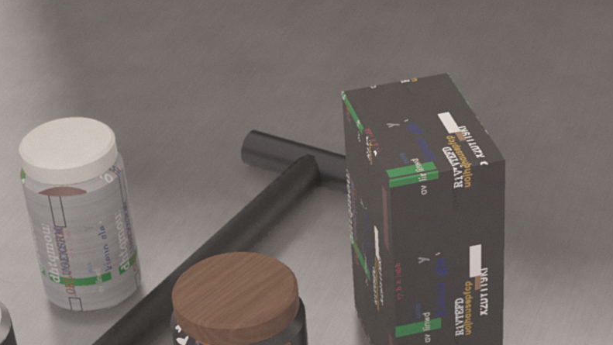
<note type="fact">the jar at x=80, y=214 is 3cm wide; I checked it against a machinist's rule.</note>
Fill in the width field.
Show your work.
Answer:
True size ≈ 3.0 cm (from the question)
So the width is 3.0 cm.
